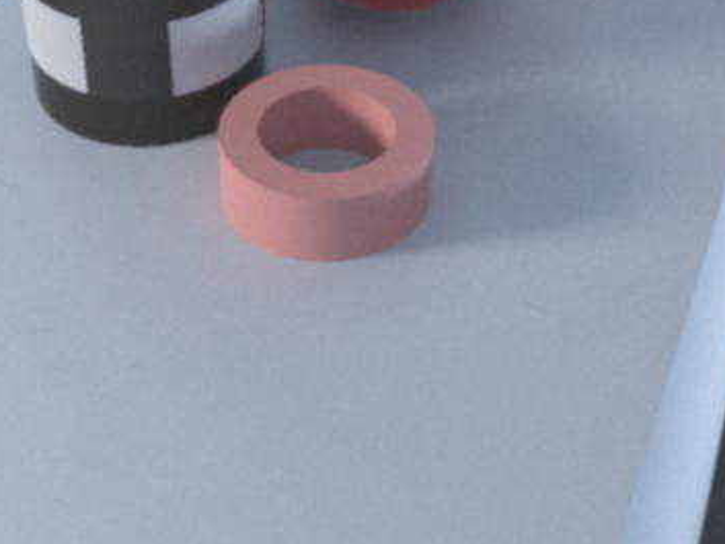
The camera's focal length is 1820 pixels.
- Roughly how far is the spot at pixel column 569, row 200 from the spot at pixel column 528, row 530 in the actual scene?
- 10 centimetres.
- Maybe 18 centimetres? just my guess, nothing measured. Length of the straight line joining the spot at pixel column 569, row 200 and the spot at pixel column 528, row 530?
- 10 centimetres.
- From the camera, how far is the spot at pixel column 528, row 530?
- 36.1 centimetres.
